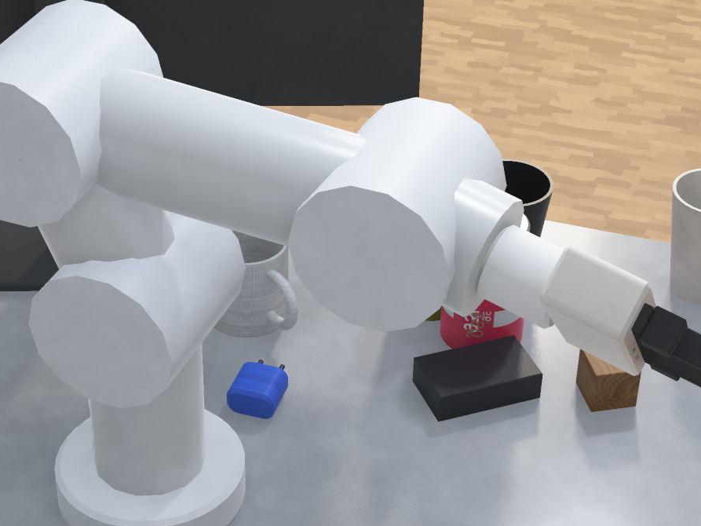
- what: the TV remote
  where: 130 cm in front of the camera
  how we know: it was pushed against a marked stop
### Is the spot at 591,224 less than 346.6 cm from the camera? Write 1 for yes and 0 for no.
1

